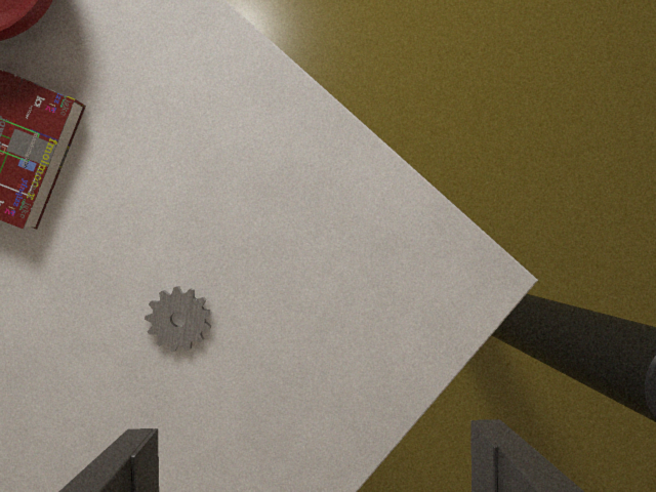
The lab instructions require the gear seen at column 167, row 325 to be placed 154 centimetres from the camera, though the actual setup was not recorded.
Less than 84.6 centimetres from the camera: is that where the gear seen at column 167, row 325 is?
Yes.
